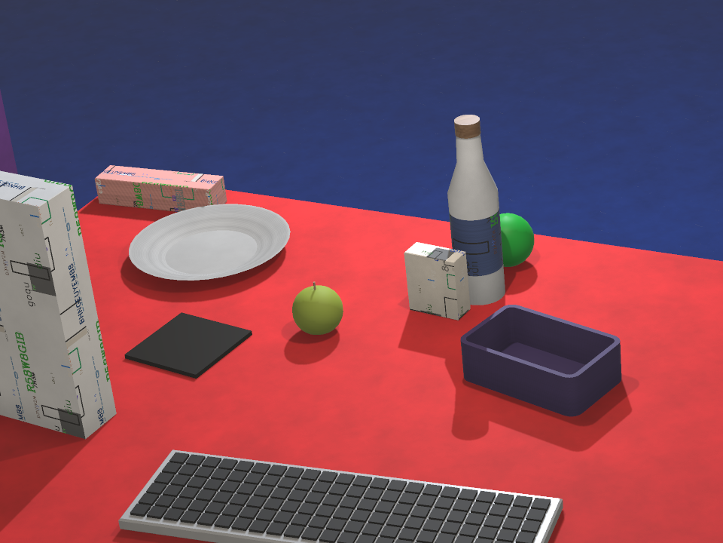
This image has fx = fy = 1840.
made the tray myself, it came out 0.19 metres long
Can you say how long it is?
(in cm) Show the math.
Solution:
Physical size = 19.0 cm (given)
So the length is 19.0 cm.
